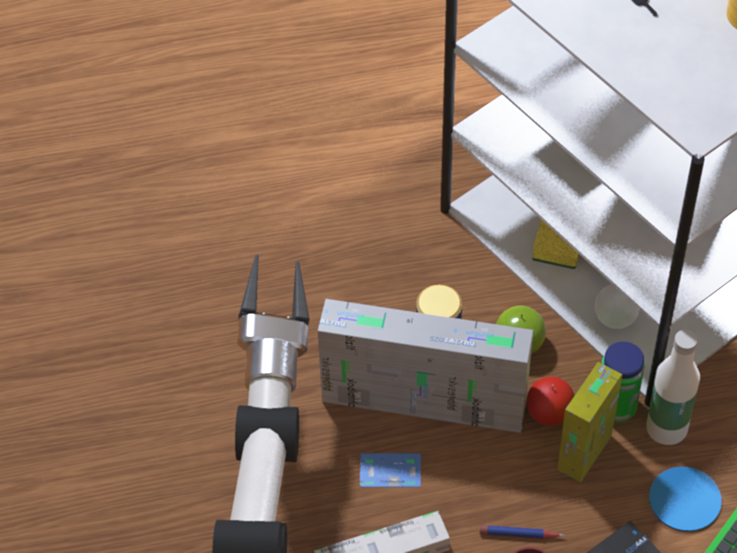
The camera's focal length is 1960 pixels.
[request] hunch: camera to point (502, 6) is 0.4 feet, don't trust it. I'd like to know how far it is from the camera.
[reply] Point (502, 6) sits about 10.8 feet away.
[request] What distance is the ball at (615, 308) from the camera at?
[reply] Roughly 9.4 feet.
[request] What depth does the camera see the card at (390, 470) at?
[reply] That's 9.1 feet.
